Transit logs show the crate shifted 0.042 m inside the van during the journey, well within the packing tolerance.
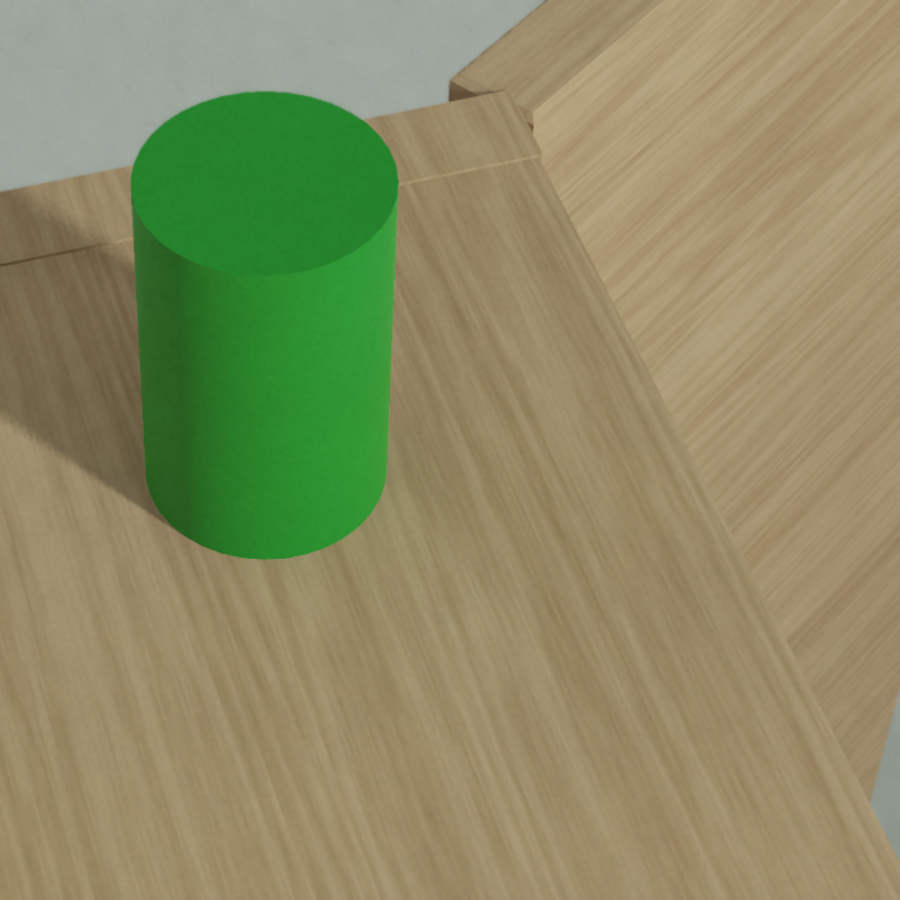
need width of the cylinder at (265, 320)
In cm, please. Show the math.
Depth: about 32.0 cm
Opposite edges: (138, 325), (391, 325)
Apparent span = 391 - 138 = 253 px
Focal length: about 2950 px
Physical span = depth * apparent span / focal length = 32.0 * 253 / 2950 = 2.7 cm
